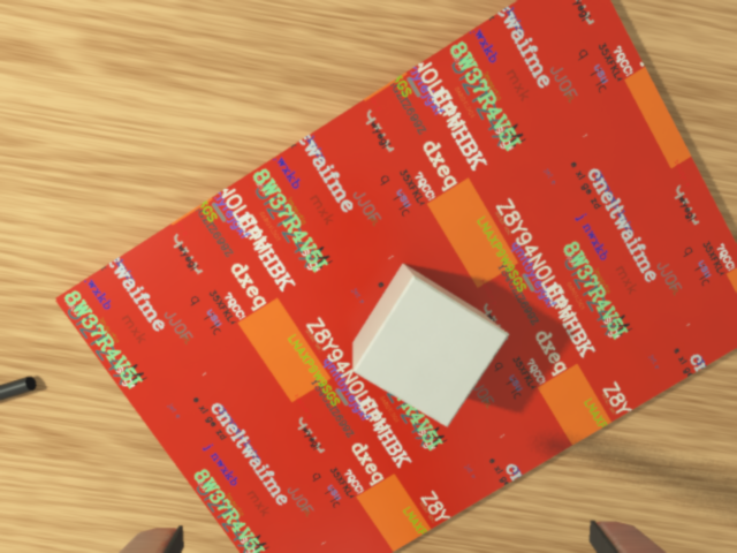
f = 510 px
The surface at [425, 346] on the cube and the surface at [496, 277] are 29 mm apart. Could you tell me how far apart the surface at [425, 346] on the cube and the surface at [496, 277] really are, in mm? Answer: 29 mm
